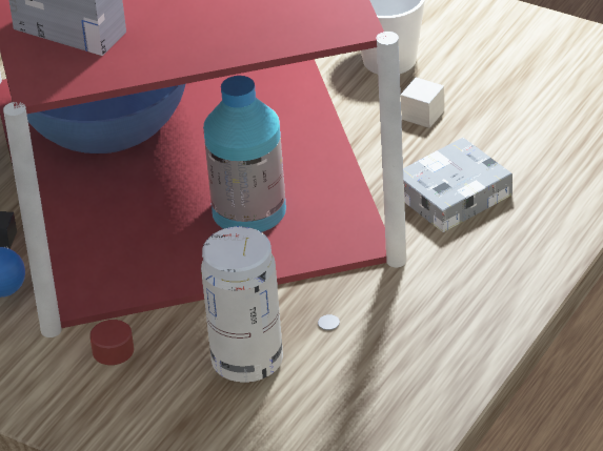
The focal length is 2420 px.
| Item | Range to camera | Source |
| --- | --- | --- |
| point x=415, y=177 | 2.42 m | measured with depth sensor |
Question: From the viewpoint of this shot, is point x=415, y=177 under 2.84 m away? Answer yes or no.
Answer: yes

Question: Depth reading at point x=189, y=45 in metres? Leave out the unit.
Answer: 2.2

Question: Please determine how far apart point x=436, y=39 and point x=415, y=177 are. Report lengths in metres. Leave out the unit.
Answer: 0.27

